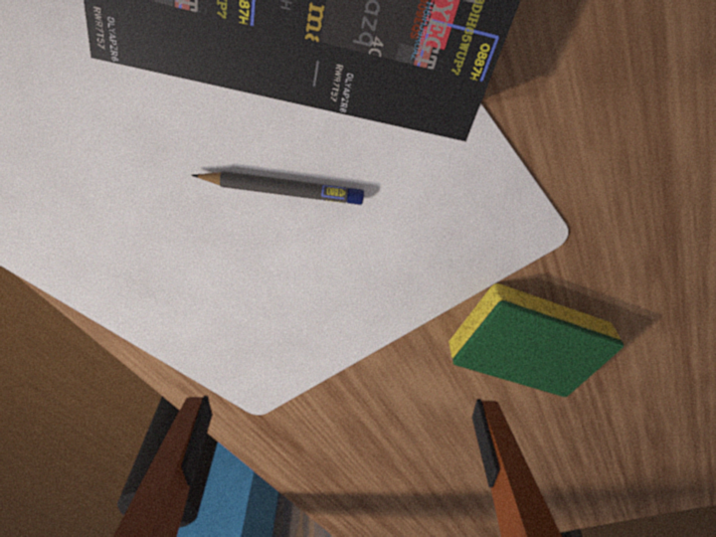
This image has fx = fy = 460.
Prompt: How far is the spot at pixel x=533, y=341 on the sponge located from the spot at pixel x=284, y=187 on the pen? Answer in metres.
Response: 0.212m or so.

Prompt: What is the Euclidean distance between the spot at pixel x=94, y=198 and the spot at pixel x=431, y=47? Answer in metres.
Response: Estimated: 0.229m.

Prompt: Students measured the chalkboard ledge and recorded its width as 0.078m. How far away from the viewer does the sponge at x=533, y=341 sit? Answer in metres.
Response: The sponge at x=533, y=341 sits about 0.341m away.

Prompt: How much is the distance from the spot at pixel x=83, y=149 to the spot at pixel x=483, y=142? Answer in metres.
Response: Straight line: 0.239m.

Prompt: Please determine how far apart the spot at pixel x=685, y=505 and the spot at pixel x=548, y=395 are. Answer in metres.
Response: That's roughly 0.3m.

